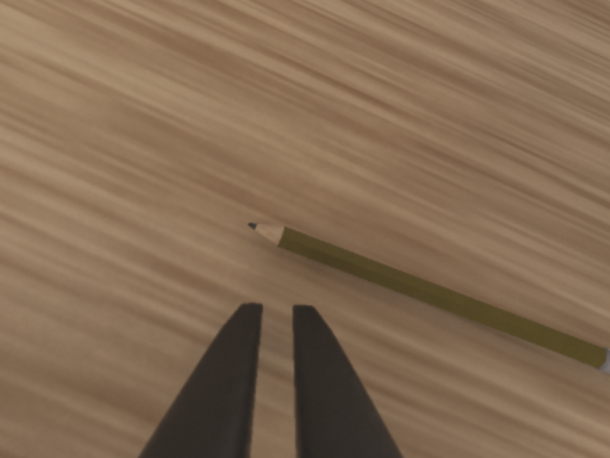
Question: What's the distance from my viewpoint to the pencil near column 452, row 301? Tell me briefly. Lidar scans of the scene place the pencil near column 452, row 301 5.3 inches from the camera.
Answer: From what you told me, 5.3 inches.

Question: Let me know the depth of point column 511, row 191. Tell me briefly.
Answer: 6.6 inches.

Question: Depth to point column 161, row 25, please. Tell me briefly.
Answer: The camera is 6.2 inches from point column 161, row 25.

